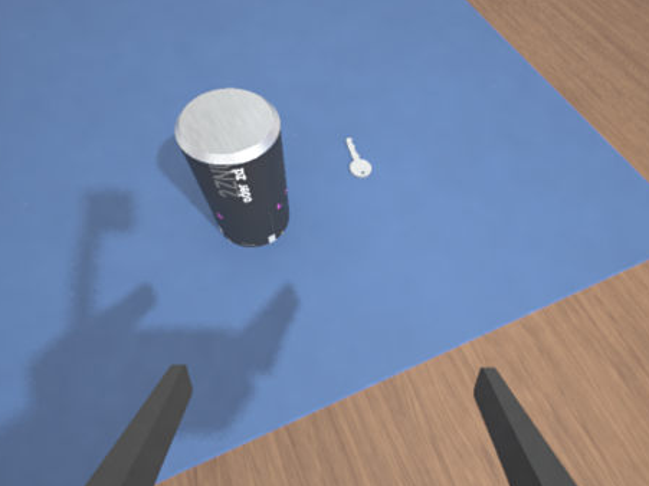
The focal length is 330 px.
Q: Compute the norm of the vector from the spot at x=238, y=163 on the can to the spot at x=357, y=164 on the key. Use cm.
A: Approximately 17.6 centimeters.
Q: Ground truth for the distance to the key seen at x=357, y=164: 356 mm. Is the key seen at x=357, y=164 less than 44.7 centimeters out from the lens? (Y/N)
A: Y.
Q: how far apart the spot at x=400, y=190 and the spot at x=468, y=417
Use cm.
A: Approximately 77.8 centimeters.
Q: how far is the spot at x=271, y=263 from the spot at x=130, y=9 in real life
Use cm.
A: Approximately 44.3 centimeters.
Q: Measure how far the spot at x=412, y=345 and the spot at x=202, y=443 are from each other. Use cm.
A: Approximately 17.2 centimeters.
